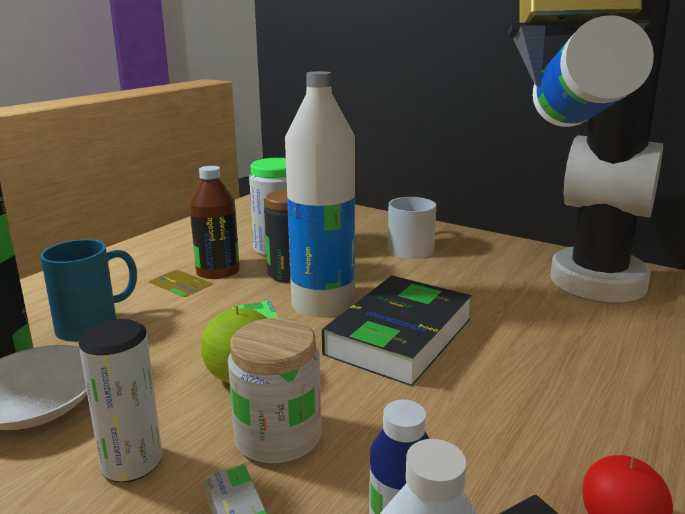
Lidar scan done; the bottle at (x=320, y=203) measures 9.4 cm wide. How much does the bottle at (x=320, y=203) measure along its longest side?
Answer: 34.7 cm
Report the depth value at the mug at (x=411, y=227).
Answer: 105 cm
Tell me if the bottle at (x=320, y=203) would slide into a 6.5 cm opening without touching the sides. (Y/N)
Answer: N
